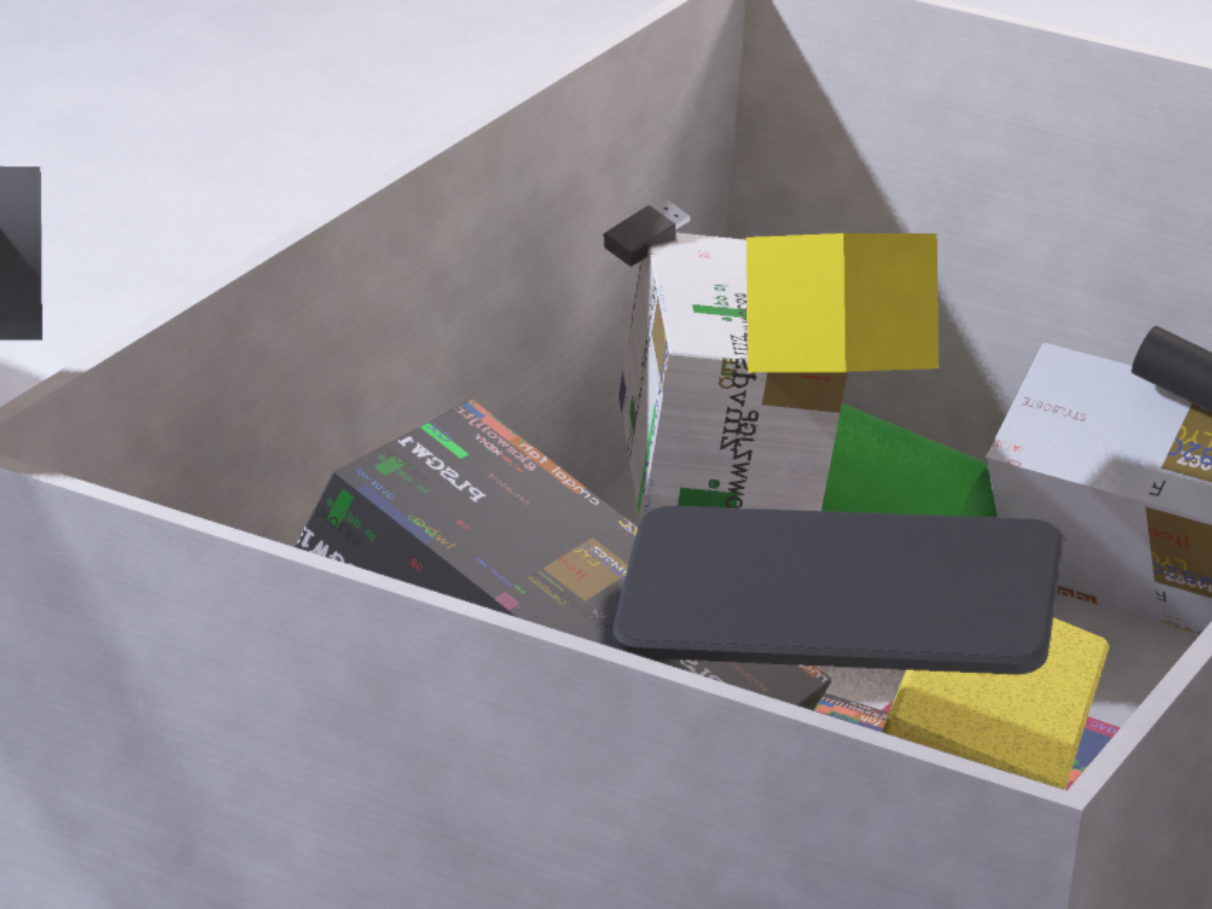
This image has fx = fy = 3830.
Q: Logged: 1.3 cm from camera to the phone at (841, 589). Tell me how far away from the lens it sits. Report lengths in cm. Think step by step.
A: 1.3 cm can't be right, so I'll go by the picture.
Real size ≈ 14.7 cm
Opposite edges: (625, 582), (1055, 597)
Apparent size = √((1055 - 625)² + (597 - 582)²) = 430 px
Distance = focal length × real size / apparent size = 3830 × 14.7 / 430 = 130.9 cm
